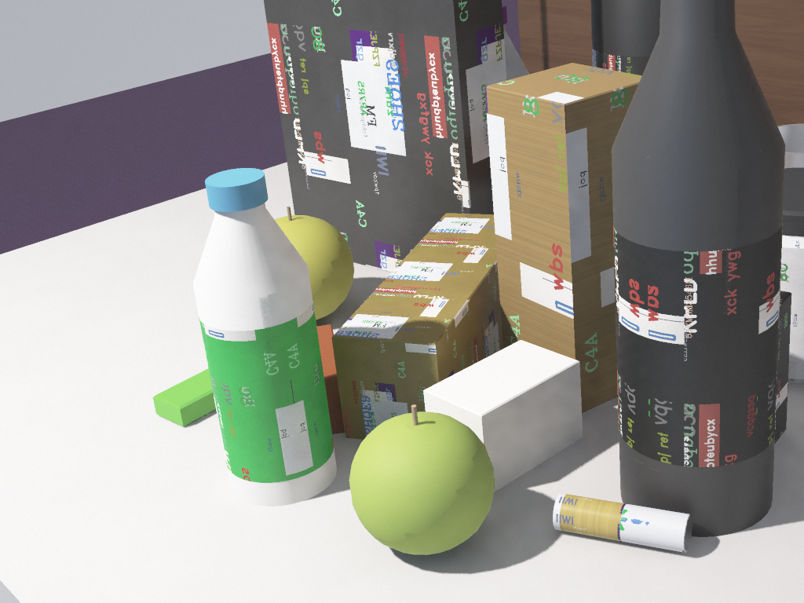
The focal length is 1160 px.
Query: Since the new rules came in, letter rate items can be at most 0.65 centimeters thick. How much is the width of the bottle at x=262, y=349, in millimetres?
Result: about 59 mm
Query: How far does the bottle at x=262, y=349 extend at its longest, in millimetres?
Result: about 182 mm
